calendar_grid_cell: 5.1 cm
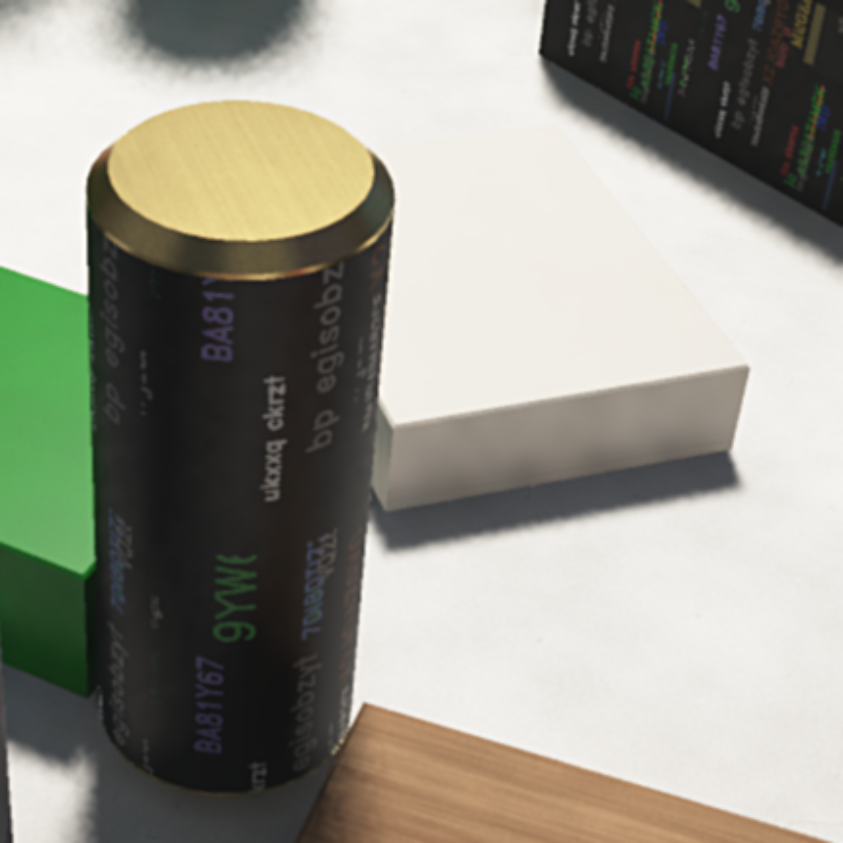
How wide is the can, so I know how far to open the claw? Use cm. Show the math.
Distance from the camera ≈ 37.8 cm
Opposite edges: (92, 447), (374, 447)
Apparent span = 374 − 92 = 282 px
Focal length ≈ 2080 px
Physical span = distance from the camera × apparent span / focal length = 37.8 × 282 / 2080 = 5.1 cm
